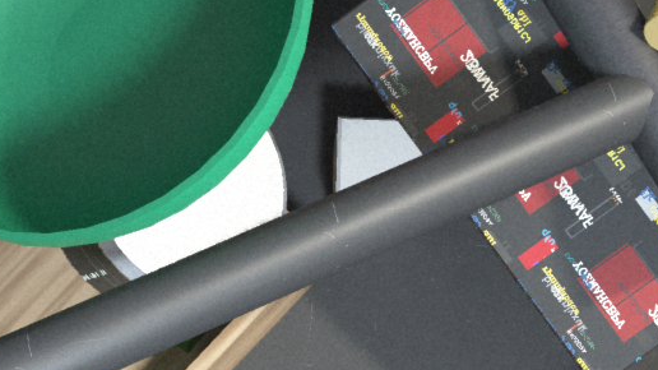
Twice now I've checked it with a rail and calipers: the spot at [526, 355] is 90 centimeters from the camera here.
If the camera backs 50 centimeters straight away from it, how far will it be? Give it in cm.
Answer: Going by the figure you gave, it's 140 centimeters.
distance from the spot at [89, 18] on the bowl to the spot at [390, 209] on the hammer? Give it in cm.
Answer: I get 13.2 centimeters.
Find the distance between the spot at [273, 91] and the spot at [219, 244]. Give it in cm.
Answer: I get 5.2 centimeters.
